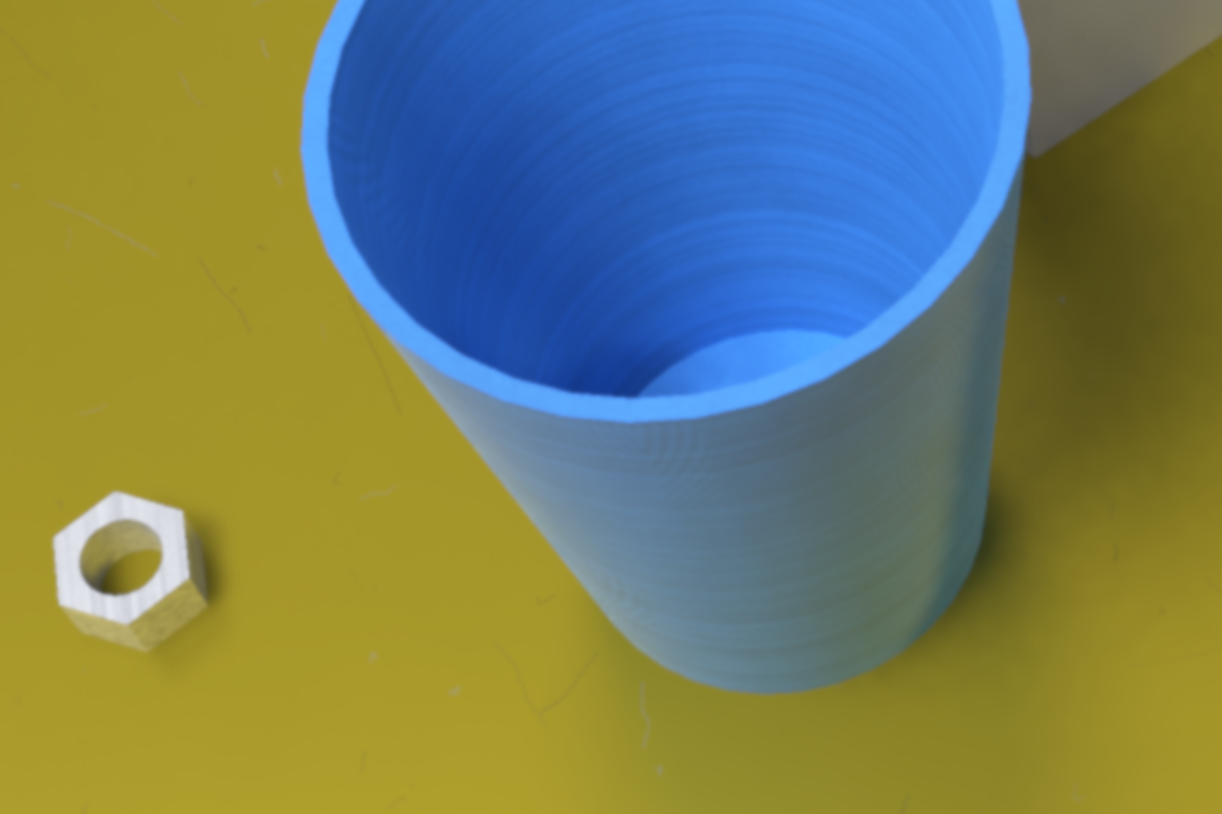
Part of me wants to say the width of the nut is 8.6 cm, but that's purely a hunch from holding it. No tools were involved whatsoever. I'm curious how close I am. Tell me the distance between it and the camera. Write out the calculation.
True size ≈ 2.2 cm
Edges: (70, 618), (192, 525)
Size in pixels = √((192 − 70)² + (618 − 525)²) = 153 px
Focal length ≈ 3300 px
Distance from the camera = focal length × true size ÷ size in pixels = 3300 × 2.2 ÷ 153 = 47.5 cm
